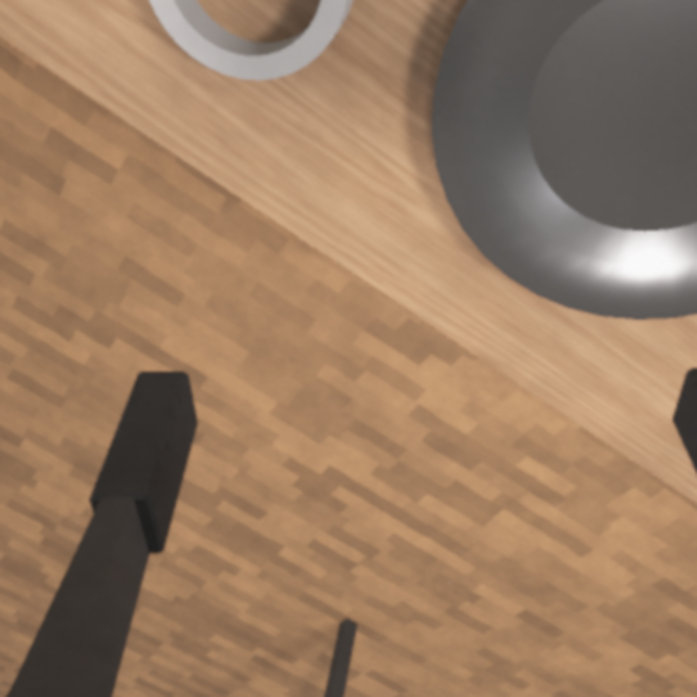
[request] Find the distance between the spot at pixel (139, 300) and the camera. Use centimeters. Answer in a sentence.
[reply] That's 140.7 cm.
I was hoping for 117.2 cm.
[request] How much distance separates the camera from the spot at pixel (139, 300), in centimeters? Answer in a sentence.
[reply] The spot at pixel (139, 300) sits about 140.7 cm away.
